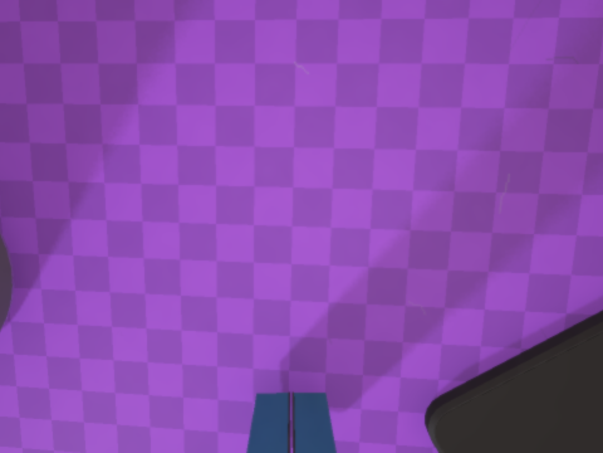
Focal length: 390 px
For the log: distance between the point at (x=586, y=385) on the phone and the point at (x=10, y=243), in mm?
200
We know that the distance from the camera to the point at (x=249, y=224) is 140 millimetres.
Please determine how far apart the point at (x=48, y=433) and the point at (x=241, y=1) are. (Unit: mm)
181
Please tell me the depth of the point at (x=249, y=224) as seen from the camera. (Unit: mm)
140
